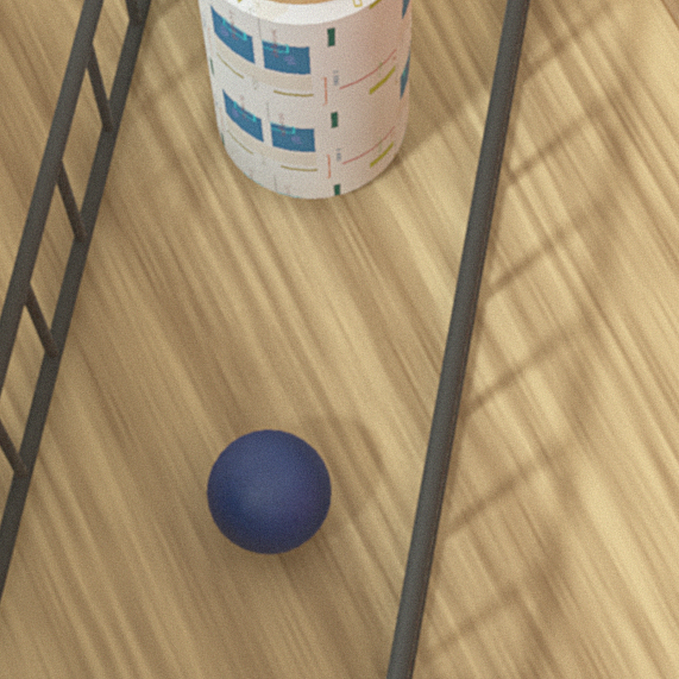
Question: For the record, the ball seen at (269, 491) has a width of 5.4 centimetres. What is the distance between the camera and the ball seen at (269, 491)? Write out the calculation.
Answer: Real size ≈ 5.4 cm (from the question)
Endpoints: (207, 492), (331, 492)
Size in pixels = 331 - 207 = 124 px
Focal length ≈ 2050 px
Distance = focal length · real size / size in pixels = 2050 · 5.4 / 124 = 89.3 cm
